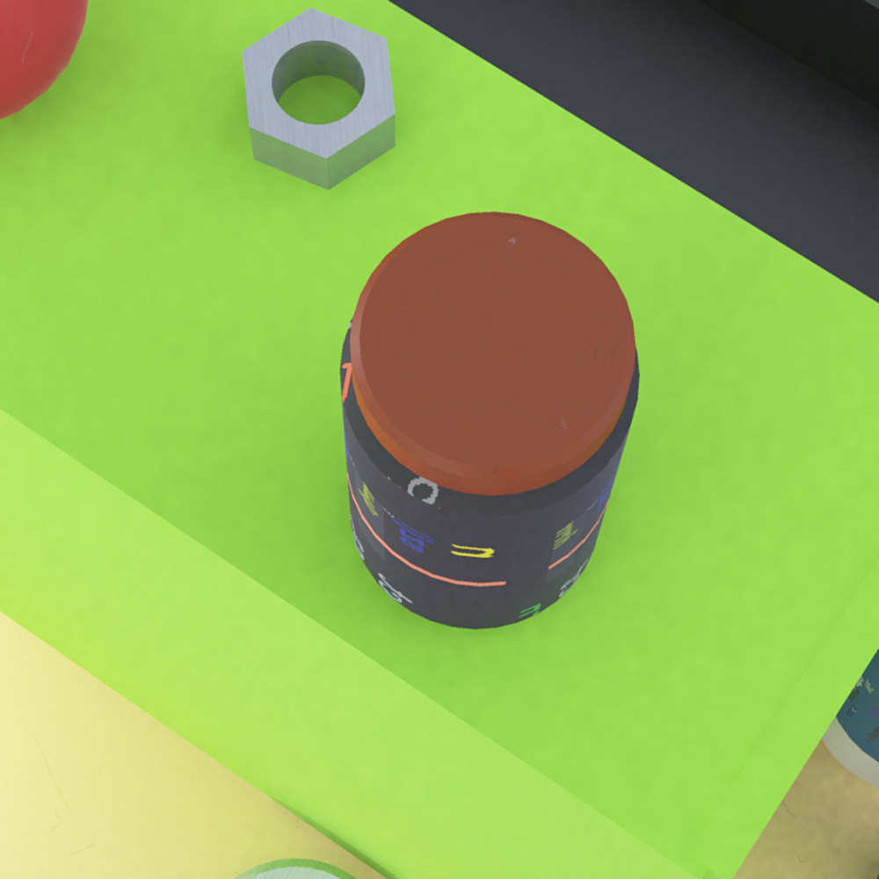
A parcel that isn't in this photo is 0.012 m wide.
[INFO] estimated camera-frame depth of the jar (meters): 0.474
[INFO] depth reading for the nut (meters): 0.628
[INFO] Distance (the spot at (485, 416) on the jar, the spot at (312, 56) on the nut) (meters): 0.188
